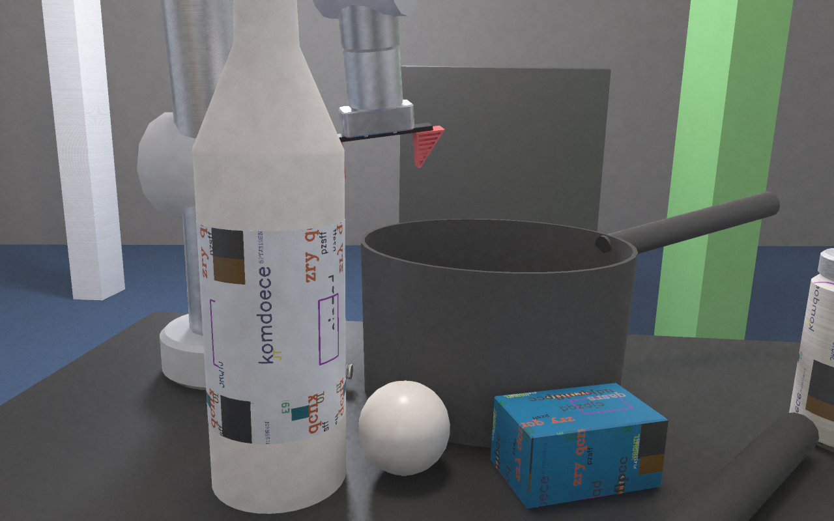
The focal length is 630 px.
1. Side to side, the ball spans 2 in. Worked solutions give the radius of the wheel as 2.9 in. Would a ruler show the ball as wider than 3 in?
no
